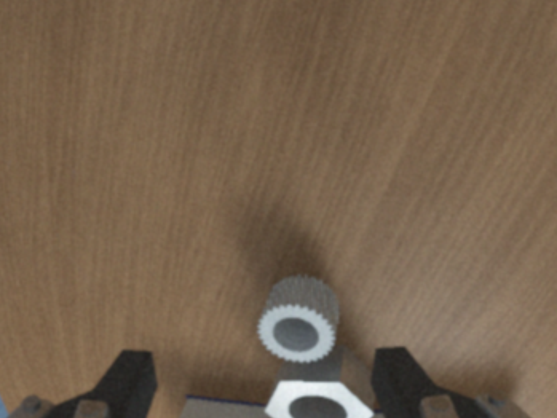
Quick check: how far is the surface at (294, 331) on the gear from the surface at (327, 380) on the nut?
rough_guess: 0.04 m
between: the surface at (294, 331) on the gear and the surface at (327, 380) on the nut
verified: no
Around 0.02 m, point to point.
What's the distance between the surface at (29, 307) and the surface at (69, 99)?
My estimate is 0.13 m.
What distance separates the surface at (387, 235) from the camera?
It's roughly 0.12 m from the lens.
